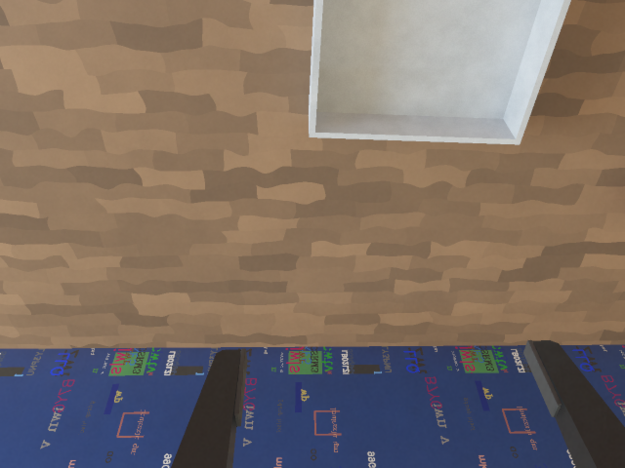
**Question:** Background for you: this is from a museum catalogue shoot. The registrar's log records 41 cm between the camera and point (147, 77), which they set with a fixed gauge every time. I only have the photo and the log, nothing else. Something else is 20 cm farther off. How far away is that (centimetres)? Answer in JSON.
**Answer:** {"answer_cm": 61}

